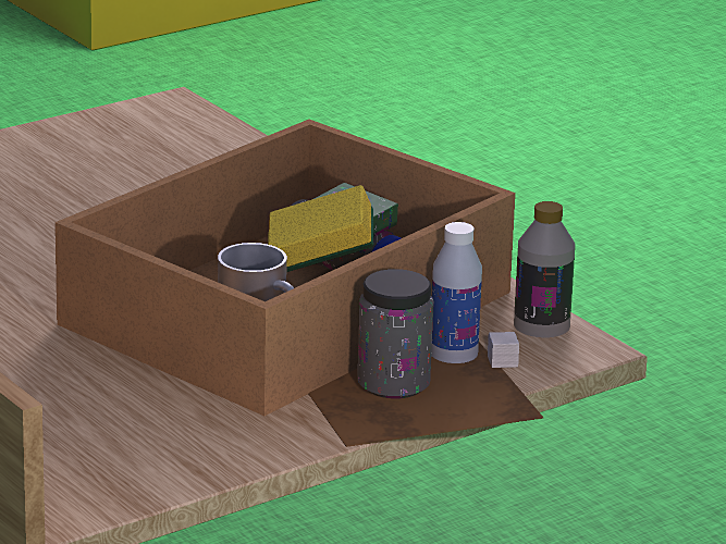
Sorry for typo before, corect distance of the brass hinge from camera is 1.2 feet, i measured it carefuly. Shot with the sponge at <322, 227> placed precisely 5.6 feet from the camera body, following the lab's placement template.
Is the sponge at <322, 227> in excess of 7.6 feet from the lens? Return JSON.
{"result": false}
